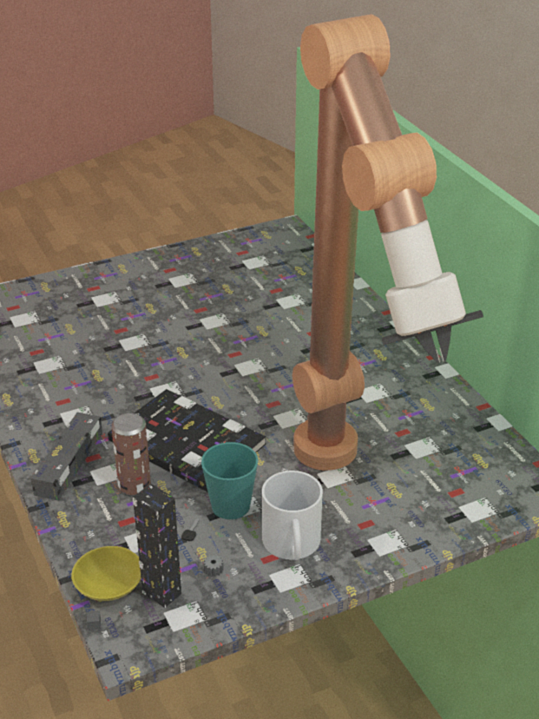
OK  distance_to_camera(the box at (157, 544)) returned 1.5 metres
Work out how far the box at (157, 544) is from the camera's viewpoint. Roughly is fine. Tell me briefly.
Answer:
I'll go with the given 1.5 metres.
